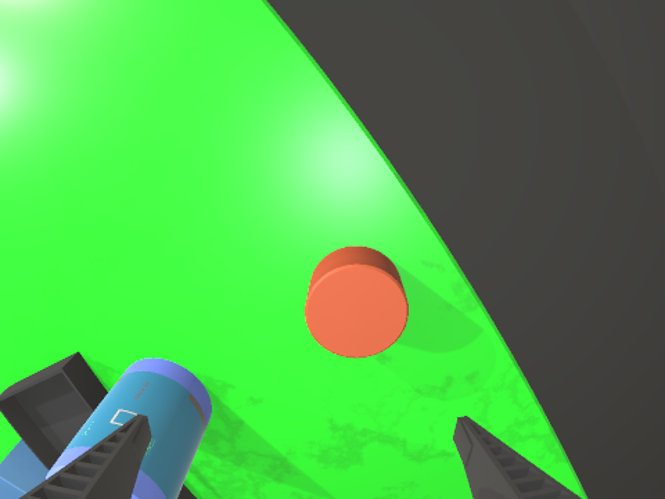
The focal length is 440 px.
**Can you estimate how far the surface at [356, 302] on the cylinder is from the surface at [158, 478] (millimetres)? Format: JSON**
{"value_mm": 122}

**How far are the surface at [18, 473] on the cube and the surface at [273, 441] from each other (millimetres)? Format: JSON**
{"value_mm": 205}

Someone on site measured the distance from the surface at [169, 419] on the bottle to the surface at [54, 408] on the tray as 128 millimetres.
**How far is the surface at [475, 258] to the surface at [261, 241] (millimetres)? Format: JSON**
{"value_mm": 1051}

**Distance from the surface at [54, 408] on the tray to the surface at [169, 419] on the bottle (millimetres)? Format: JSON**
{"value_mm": 128}

